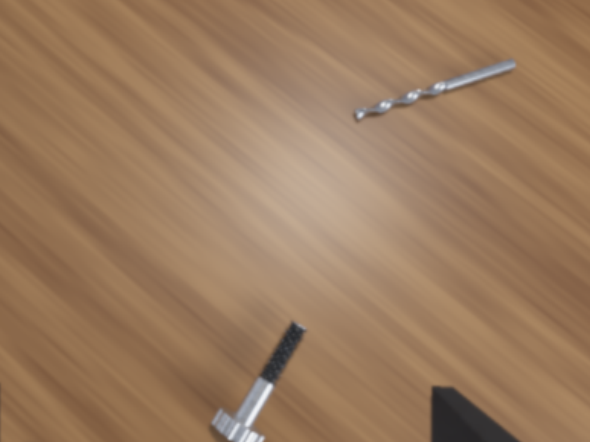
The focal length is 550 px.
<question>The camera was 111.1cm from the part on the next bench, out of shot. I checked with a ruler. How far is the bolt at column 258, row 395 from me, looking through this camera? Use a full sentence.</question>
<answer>The camera is separated from the bolt at column 258, row 395 by 19.7cm.</answer>
